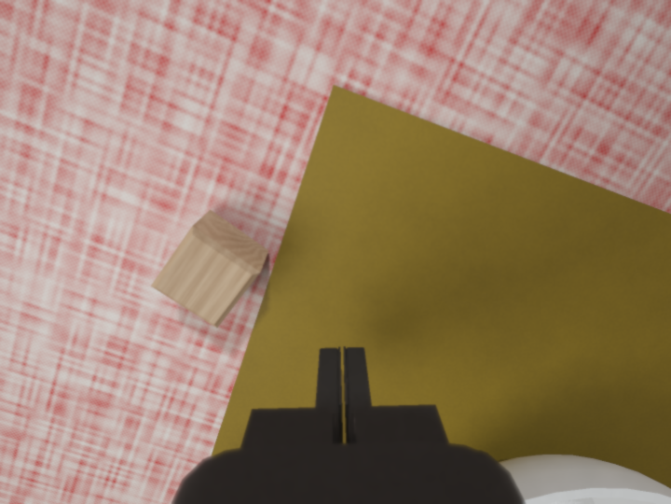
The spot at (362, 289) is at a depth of 12.3 cm.
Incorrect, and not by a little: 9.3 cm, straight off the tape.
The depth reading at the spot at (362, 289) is 9.3 cm.
